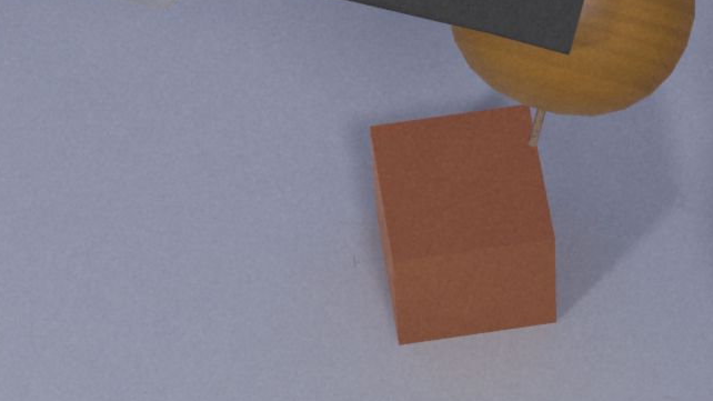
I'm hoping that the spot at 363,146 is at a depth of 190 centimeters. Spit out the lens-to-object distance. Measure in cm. 159 centimeters
